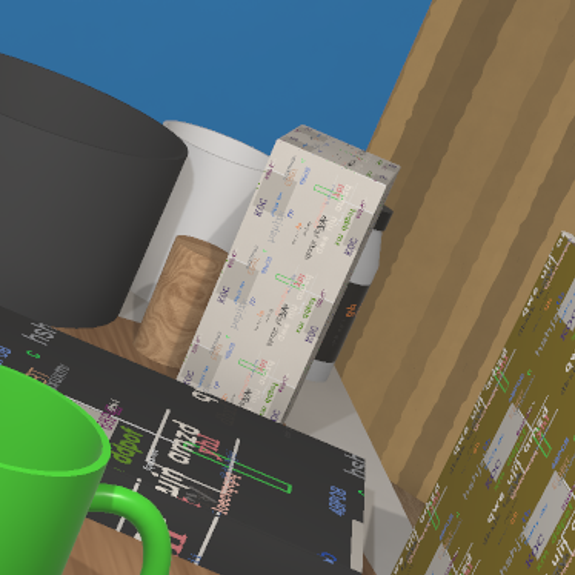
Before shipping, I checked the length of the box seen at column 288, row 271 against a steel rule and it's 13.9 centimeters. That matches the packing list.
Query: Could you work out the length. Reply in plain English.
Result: It's 13.9 centimeters, as stated.
